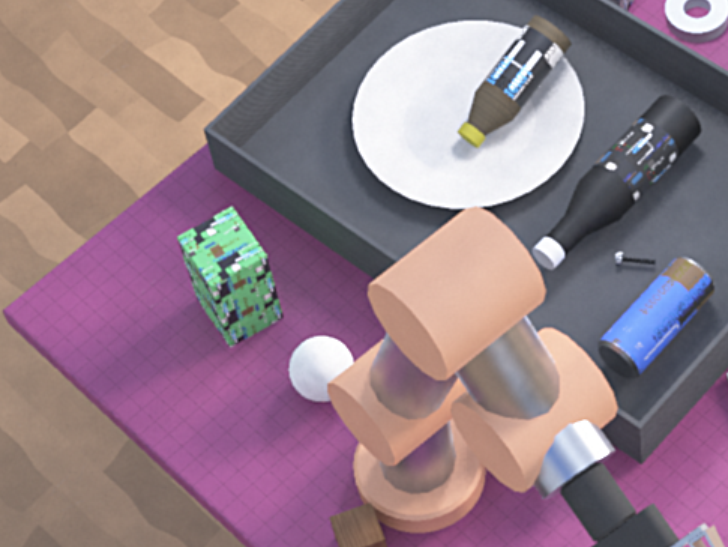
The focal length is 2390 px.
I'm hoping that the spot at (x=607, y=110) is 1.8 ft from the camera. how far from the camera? roughly 8.6 ft
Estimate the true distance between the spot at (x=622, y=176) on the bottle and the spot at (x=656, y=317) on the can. roughly 0.6 ft
